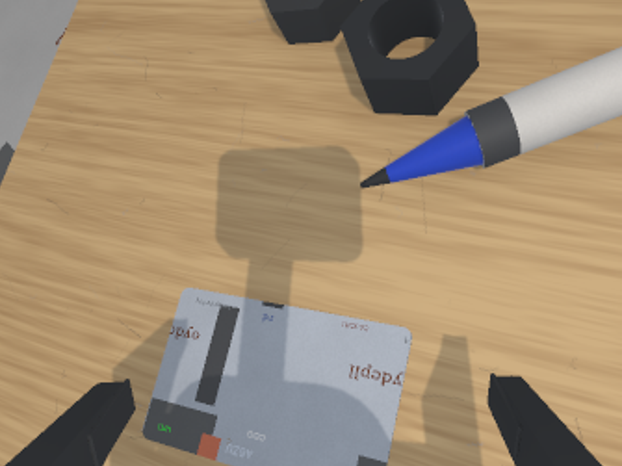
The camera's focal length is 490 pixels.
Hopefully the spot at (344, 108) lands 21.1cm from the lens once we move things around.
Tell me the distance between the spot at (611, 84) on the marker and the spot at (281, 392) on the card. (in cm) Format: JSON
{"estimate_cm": 13.3}
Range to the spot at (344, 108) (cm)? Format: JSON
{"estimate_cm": 18.3}
